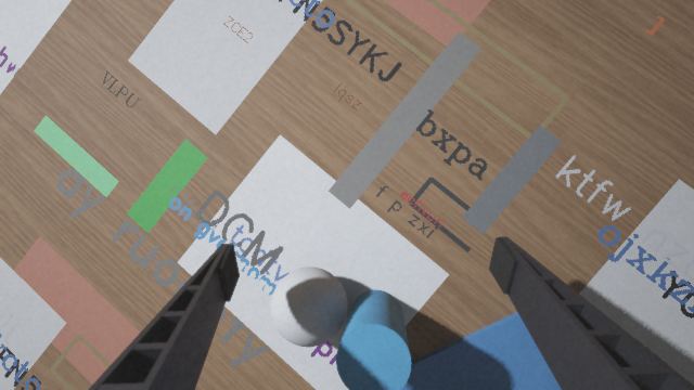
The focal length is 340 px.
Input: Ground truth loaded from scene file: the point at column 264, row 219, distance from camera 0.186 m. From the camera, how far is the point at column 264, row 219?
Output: 0.186 m
